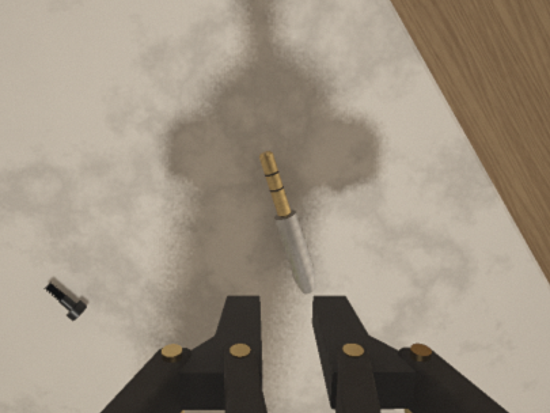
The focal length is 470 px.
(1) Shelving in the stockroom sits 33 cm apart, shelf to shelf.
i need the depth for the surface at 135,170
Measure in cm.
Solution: 20.7 cm
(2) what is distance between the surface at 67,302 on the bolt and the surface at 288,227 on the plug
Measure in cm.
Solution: 11.2 cm
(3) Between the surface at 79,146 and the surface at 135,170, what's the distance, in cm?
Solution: 2.7 cm
